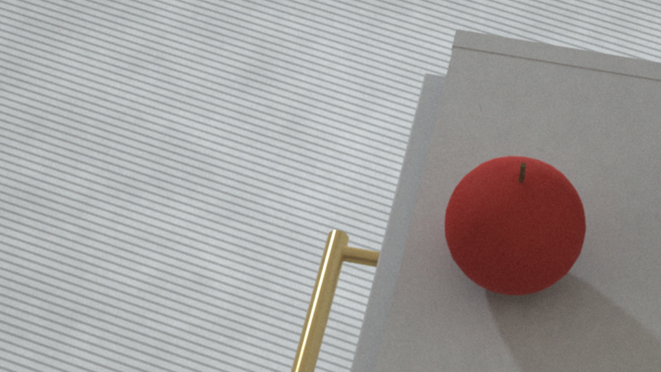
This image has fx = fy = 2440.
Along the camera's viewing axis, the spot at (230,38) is 214.1 cm out.
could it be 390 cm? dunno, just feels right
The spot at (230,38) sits 214.1 cm from the camera.
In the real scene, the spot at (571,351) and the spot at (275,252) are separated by 91.3 cm, point to point.
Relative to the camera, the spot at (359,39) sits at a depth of 214.7 cm.
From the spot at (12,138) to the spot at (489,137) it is 95.2 cm.
